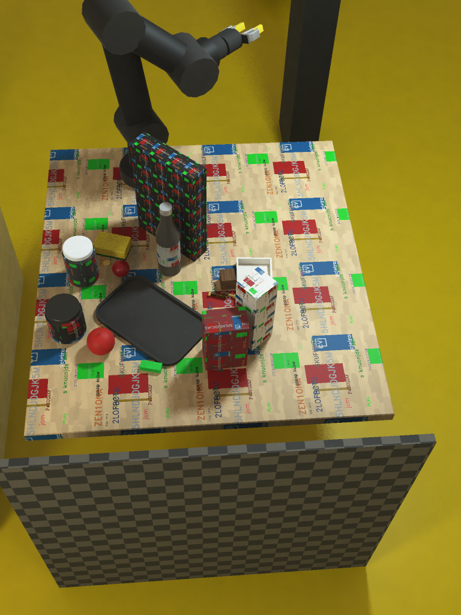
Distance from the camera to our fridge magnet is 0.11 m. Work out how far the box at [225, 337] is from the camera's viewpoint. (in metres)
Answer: approx. 1.67 m
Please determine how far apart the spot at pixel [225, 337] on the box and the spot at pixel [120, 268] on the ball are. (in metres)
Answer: approx. 0.39 m
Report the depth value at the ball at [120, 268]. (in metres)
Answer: approx. 1.9 m
